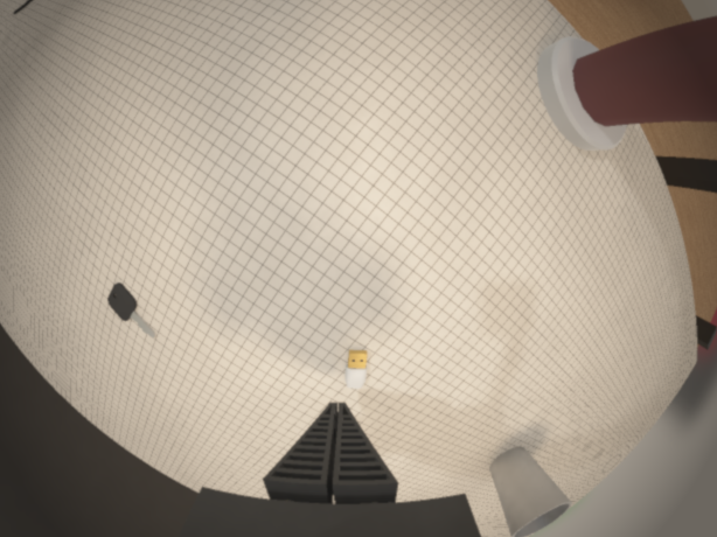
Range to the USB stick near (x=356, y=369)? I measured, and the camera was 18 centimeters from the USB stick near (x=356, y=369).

18 centimeters

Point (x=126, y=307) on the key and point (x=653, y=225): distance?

47 centimeters

